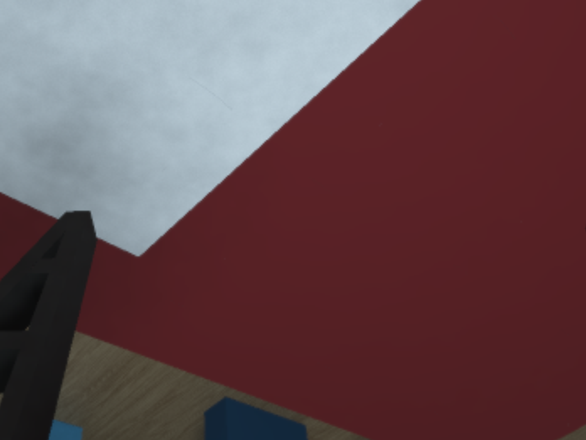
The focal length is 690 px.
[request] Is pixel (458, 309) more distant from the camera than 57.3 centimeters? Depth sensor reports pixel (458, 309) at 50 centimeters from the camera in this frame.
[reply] no
